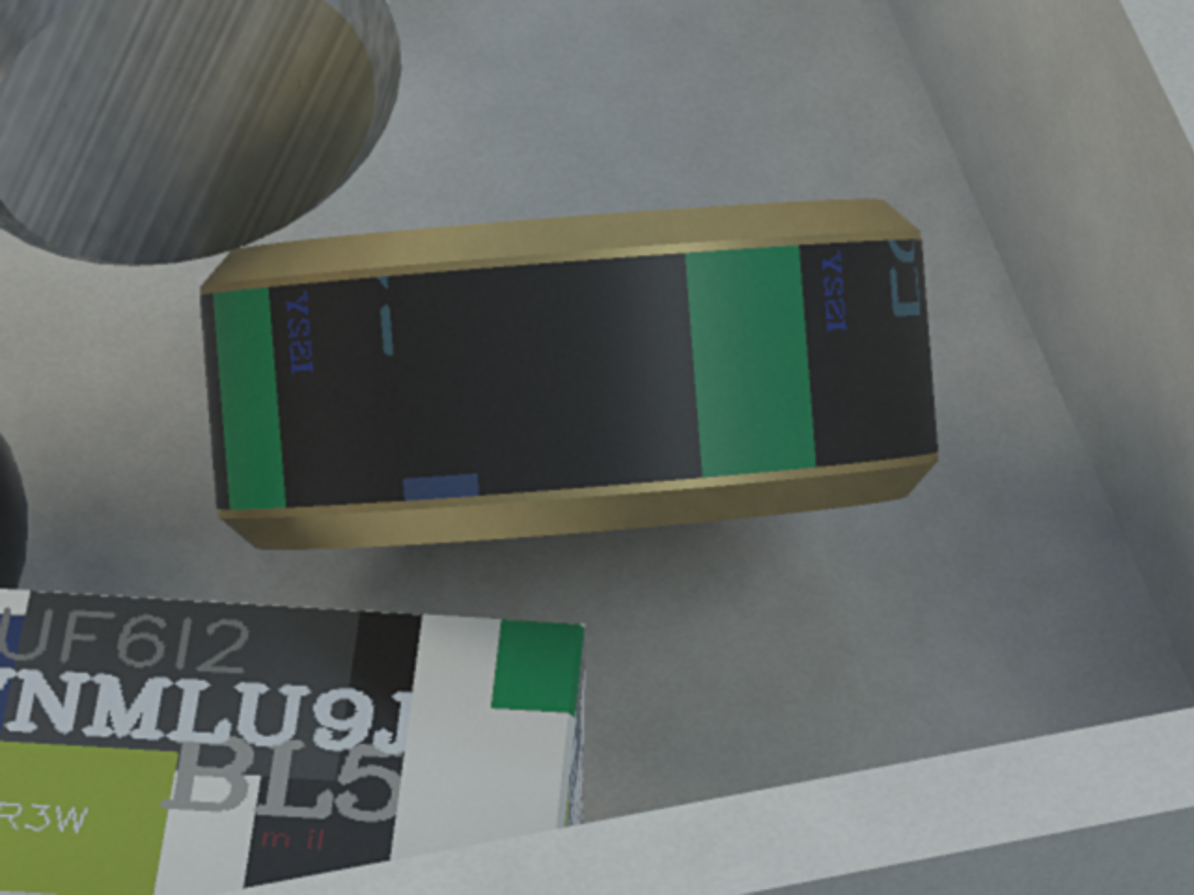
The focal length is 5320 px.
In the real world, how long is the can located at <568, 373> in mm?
84 mm
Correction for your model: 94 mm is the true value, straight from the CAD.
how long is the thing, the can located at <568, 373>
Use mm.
94 mm
